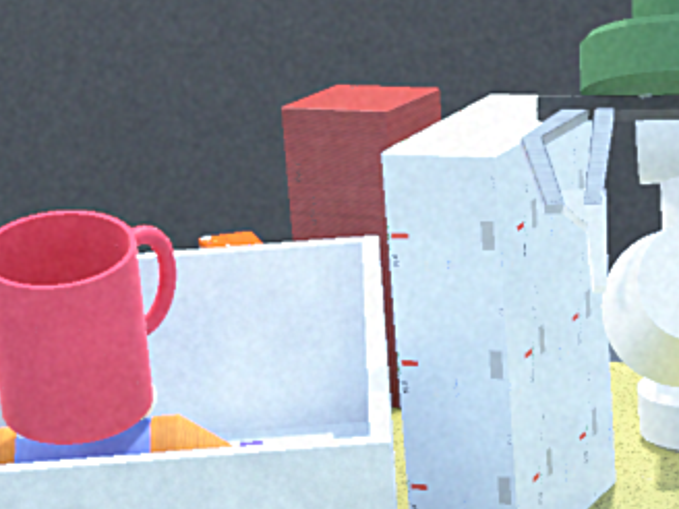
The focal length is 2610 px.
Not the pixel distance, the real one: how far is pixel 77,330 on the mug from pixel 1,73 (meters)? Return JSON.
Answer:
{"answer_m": 2.84}
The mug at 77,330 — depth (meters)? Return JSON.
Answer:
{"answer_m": 1.36}
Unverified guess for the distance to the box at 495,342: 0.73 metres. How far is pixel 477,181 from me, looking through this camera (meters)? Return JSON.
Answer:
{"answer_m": 1.33}
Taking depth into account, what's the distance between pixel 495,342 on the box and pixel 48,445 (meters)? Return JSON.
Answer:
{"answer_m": 0.27}
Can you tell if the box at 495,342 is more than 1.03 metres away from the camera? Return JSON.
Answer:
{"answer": true}
